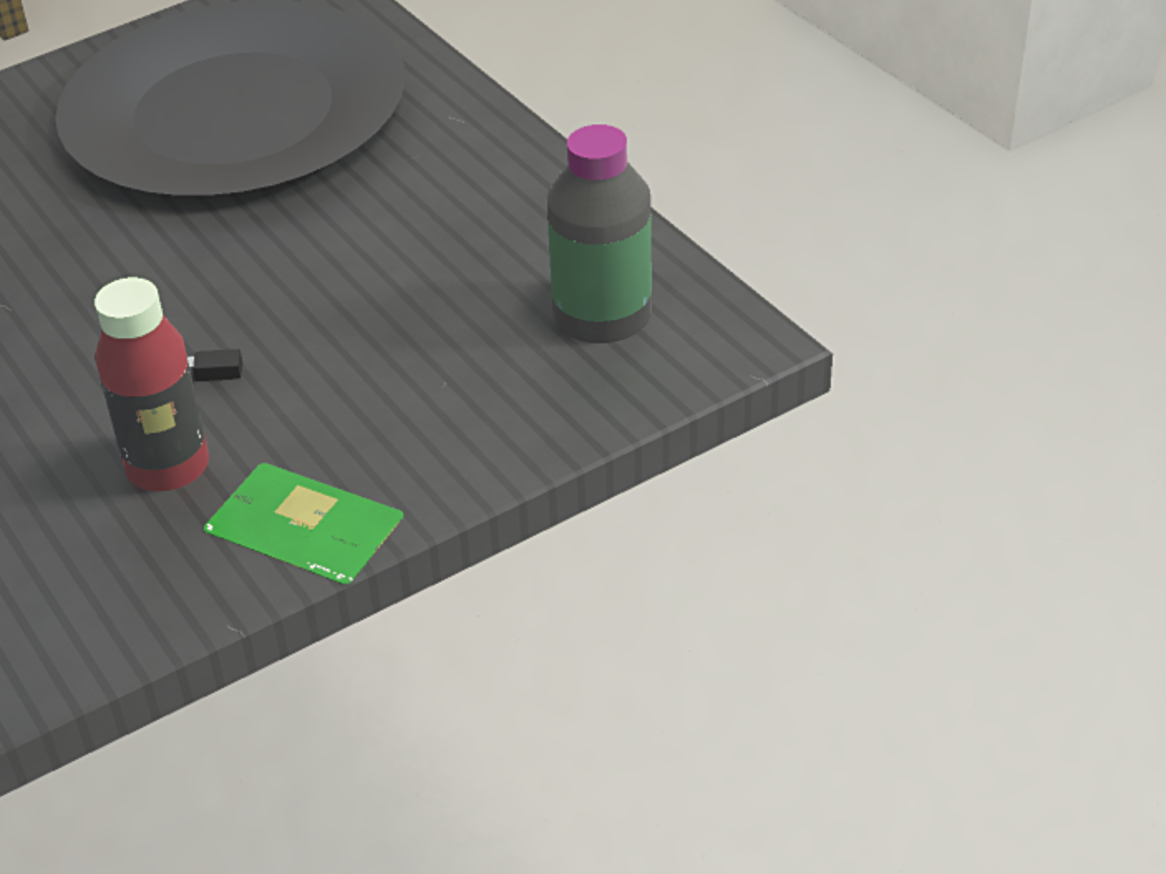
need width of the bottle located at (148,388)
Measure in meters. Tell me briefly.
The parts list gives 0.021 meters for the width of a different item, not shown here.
Close to 0.042 meters.
